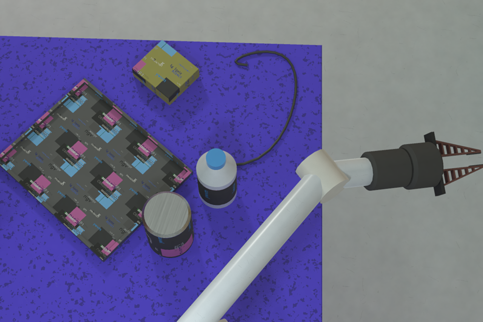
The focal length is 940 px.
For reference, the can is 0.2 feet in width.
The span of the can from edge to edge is 0.2 feet.
